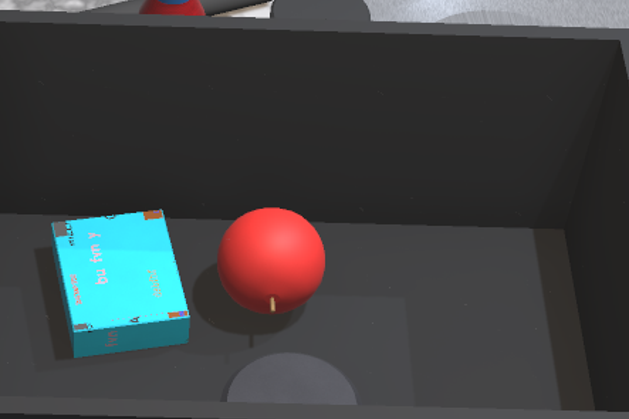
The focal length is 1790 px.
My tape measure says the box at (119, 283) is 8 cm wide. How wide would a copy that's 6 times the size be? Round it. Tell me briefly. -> That comes to 48 cm.
